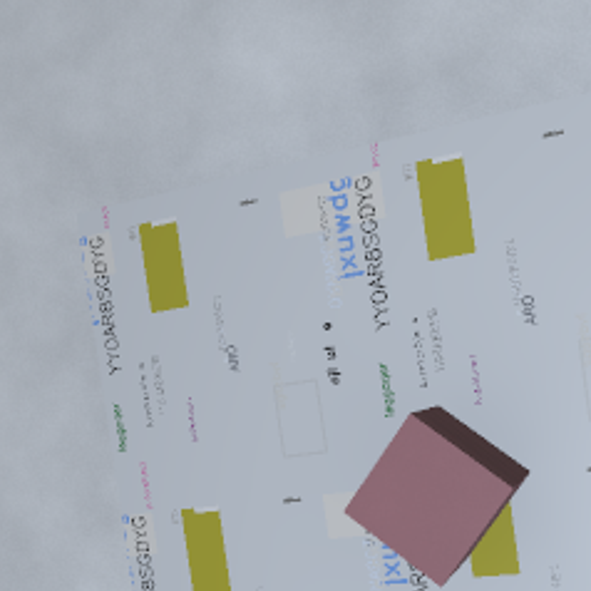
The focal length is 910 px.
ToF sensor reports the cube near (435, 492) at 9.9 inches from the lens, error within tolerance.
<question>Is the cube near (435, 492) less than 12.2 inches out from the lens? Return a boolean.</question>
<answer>true</answer>
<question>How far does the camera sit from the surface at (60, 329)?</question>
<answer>15.7 inches</answer>
